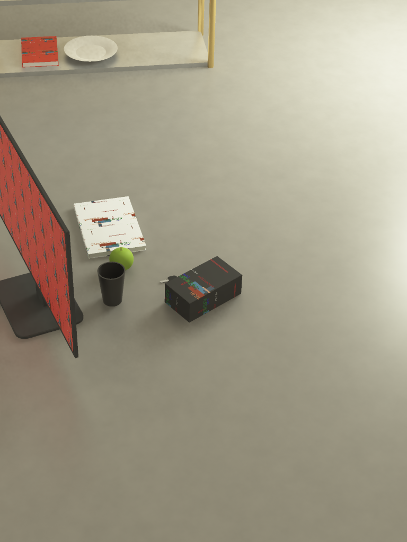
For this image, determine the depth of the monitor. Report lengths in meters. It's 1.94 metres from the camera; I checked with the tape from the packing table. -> 1.94 metres
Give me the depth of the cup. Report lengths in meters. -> 2.06 metres
